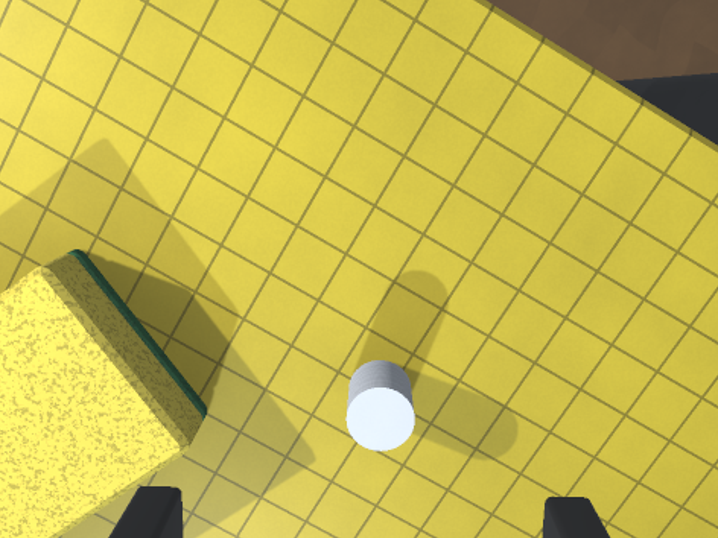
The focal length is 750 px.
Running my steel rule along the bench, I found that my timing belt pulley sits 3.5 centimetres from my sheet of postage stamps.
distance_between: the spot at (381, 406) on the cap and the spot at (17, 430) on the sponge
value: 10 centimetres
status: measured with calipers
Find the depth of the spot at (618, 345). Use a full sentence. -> The z-distance from the camera to the spot at (618, 345) is 22.5 centimetres.
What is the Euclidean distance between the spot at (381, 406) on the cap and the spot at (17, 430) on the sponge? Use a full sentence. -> Measured point to point, the spot at (381, 406) on the cap and the spot at (17, 430) on the sponge are 10 centimetres apart.
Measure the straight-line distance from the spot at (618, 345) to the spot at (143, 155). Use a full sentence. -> The 3D distance between the spot at (618, 345) and the spot at (143, 155) comes to 15 centimetres.
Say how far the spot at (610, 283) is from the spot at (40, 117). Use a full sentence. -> From the spot at (610, 283) to the spot at (40, 117) it is 17.1 centimetres.
